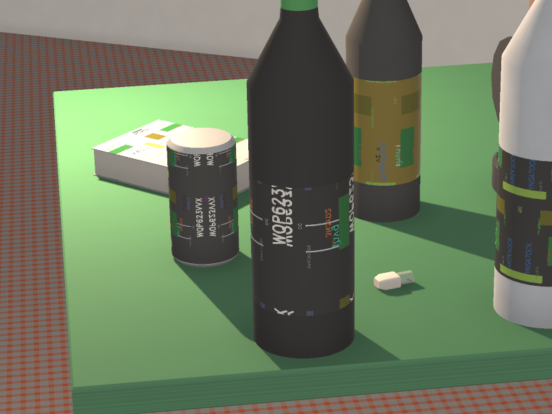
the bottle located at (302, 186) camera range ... 1.3 m
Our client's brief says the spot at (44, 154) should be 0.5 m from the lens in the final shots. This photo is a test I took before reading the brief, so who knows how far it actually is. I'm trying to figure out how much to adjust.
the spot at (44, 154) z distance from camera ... 4.5 m
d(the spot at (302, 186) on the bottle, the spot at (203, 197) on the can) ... 0.2 m
